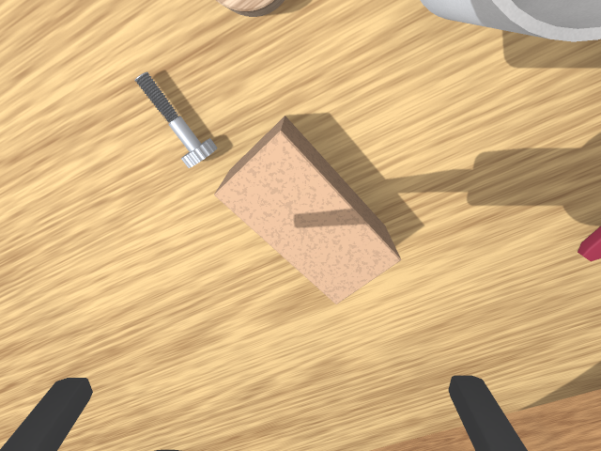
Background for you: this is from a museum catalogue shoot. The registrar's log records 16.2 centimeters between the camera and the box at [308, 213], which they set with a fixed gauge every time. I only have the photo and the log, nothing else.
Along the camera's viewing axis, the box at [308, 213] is 16.2 centimeters out.
